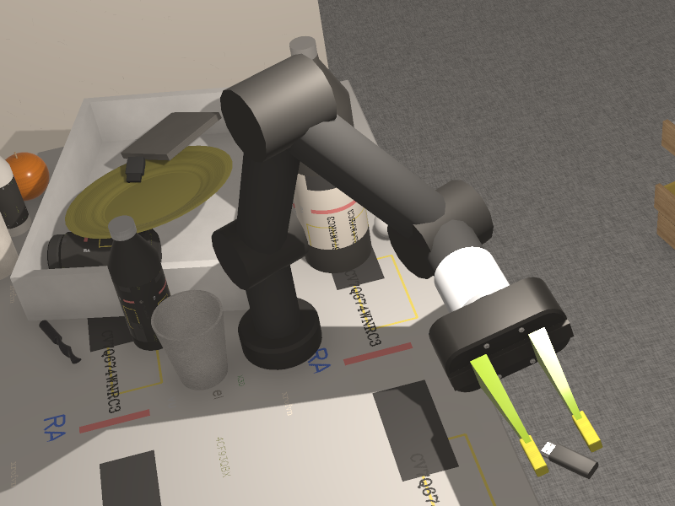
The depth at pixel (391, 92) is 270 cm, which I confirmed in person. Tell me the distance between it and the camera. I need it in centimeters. 270
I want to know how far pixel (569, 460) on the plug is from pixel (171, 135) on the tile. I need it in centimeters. 72.4
